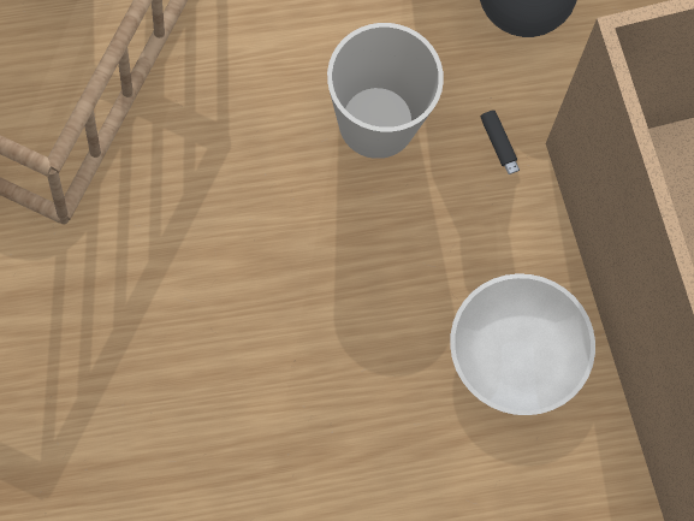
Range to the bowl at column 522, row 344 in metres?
1.45
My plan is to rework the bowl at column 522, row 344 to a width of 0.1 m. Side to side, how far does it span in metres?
0.09
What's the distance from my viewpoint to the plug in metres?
1.49
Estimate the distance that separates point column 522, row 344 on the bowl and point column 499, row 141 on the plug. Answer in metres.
0.14
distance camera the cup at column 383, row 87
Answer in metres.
1.5
